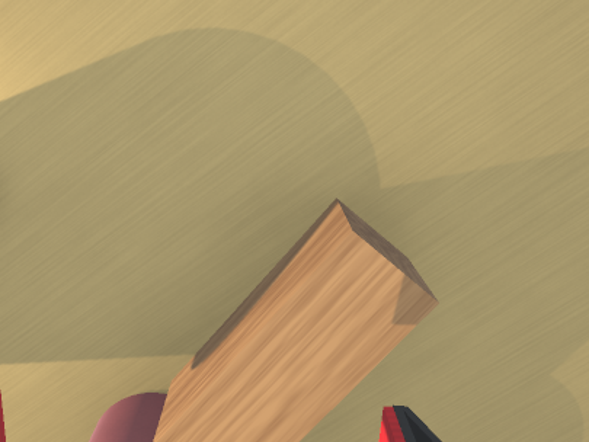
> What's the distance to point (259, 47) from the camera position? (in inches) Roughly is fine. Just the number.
7
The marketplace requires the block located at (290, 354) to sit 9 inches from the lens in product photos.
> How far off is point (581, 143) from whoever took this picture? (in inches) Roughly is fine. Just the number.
7
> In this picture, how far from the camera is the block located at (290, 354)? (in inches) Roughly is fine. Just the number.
6
